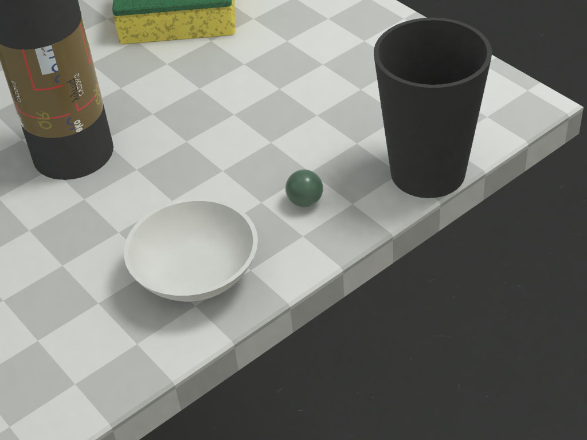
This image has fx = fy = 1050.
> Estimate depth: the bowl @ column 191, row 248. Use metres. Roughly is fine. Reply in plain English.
The z-distance from the camera to the bowl @ column 191, row 248 is 0.69 m.
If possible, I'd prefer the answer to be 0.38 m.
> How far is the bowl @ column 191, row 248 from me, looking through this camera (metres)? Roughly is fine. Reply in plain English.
The bowl @ column 191, row 248 is at a depth of 0.69 m.
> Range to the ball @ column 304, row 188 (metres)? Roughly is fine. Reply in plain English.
The ball @ column 304, row 188 sits 0.7 m from the camera.
